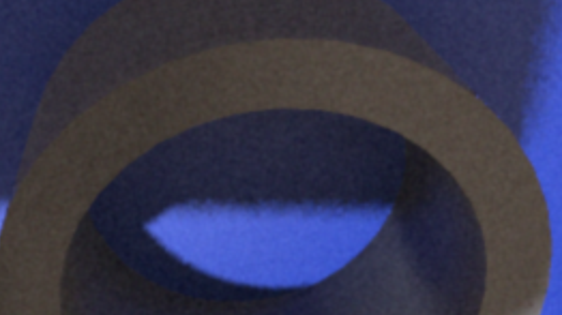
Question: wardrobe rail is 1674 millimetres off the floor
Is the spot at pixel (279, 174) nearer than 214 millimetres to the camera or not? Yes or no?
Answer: Yes.

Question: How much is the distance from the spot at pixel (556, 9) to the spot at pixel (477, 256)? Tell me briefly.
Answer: About 62 millimetres, straight-line.

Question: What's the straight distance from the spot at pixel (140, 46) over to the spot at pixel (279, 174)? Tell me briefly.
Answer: Around 65 millimetres.

